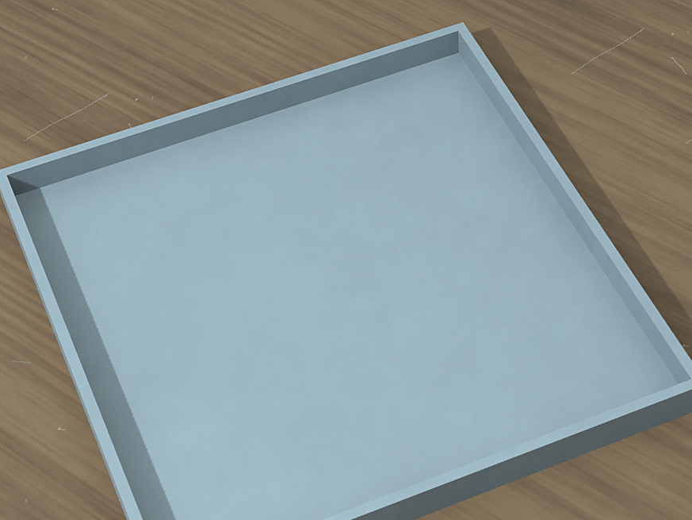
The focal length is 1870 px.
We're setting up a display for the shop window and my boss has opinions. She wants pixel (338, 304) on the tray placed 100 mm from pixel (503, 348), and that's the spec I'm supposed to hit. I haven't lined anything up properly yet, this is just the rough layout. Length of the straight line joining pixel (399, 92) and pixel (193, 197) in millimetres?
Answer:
My estimate is 142 mm.
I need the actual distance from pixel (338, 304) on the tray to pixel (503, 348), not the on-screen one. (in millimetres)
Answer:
Close to 94 mm.
